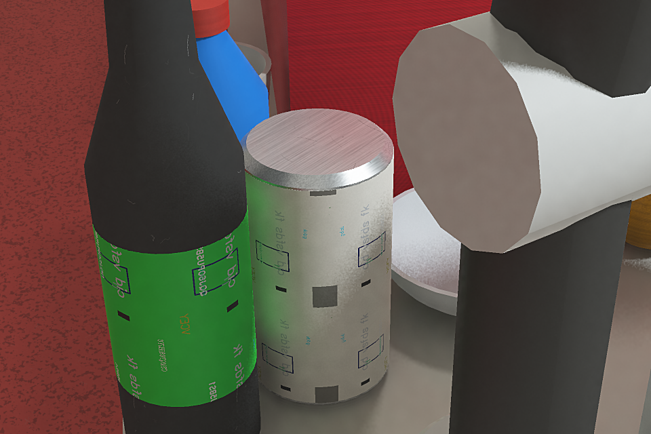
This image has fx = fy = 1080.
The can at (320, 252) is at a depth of 443 millimetres.
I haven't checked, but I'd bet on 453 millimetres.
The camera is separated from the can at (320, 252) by 443 millimetres.
